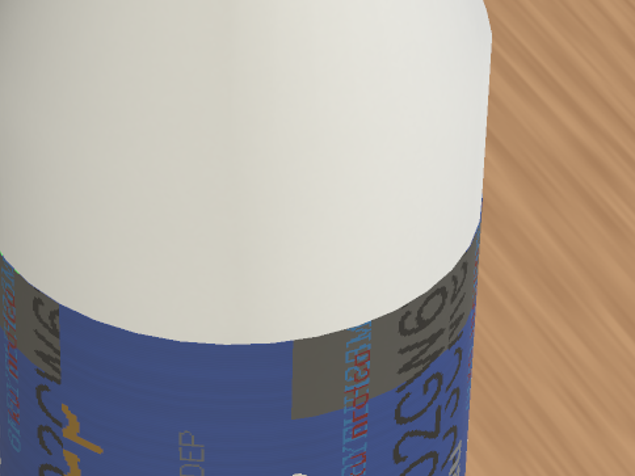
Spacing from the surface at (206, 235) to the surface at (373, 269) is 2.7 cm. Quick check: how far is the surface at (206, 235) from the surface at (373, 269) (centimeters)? 2.7 cm
